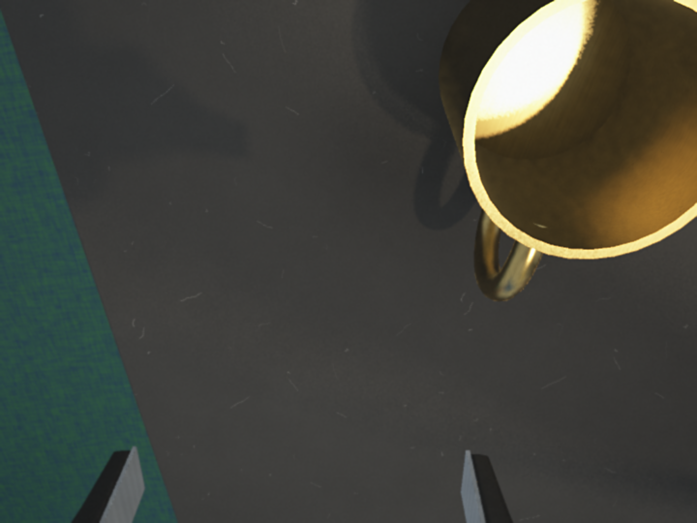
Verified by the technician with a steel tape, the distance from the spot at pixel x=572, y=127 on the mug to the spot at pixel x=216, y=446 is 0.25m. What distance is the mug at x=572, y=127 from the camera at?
roughly 0.259m
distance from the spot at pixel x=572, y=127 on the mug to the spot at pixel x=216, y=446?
0.25m
